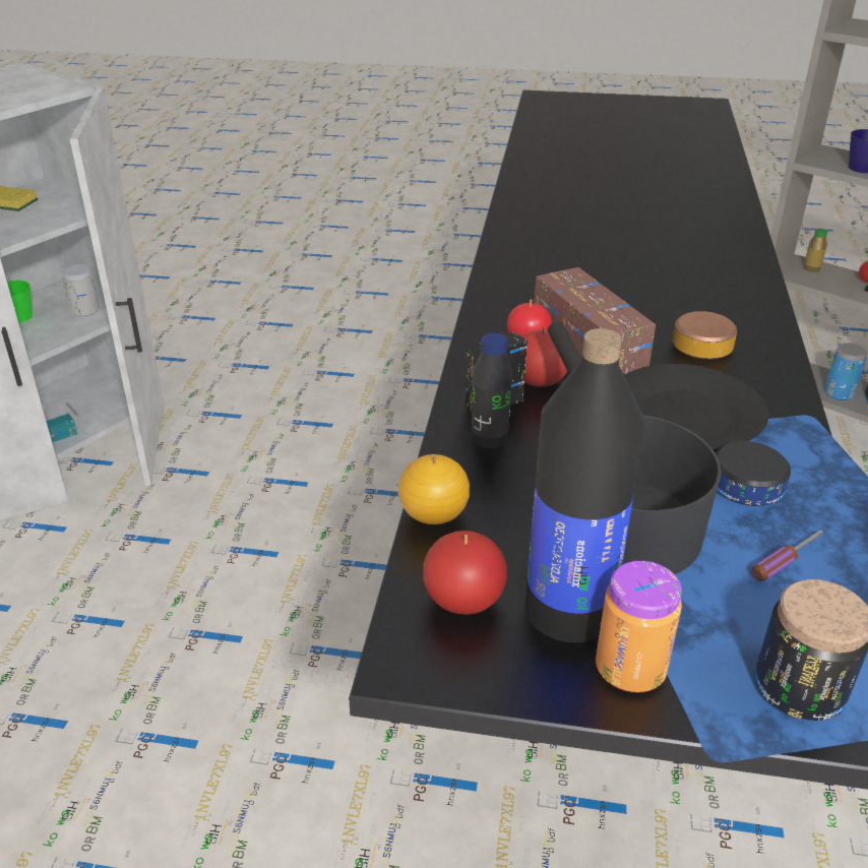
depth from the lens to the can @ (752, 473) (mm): 1073
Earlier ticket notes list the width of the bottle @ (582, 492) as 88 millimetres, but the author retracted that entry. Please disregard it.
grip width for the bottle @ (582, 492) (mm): 84
